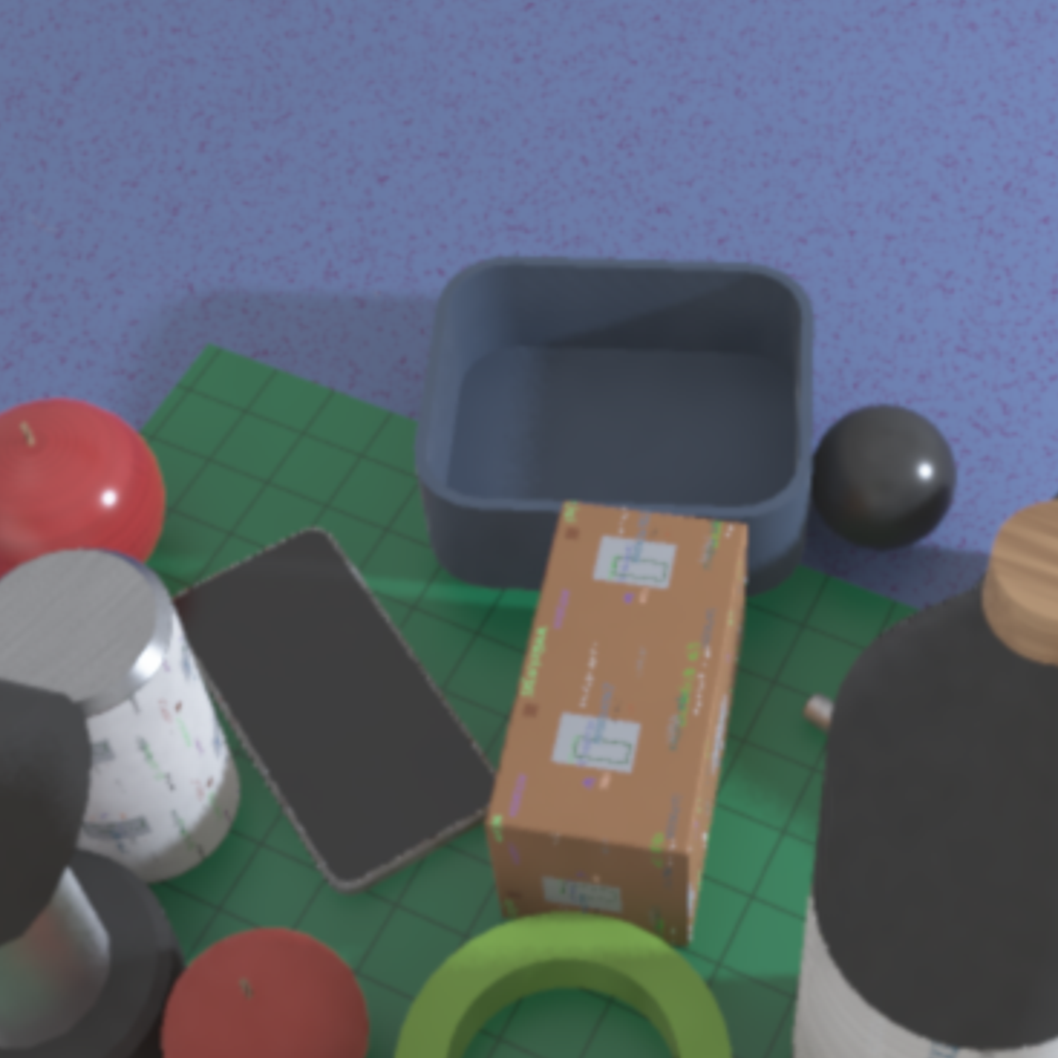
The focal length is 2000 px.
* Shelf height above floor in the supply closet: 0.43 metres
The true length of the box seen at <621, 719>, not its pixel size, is 0.14 metres.
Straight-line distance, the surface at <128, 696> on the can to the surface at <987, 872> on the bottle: 0.295 metres.
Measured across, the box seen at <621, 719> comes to 0.069 metres.
